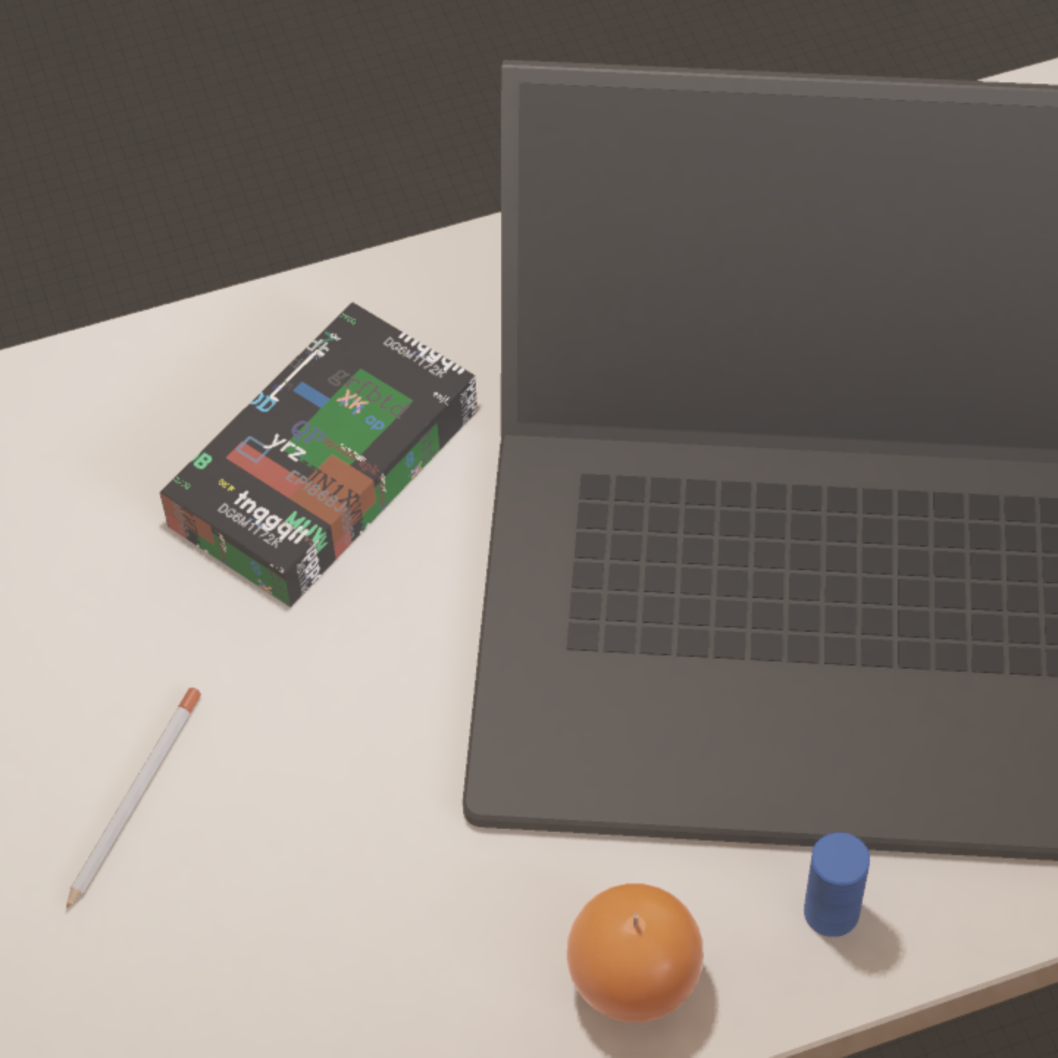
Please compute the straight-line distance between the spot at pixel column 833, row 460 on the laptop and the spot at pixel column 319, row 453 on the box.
27.8 cm

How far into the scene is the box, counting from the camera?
135.9 cm

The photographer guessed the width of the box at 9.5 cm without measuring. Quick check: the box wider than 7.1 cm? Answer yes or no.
yes

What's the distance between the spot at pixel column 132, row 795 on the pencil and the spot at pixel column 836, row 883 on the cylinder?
35.6 cm

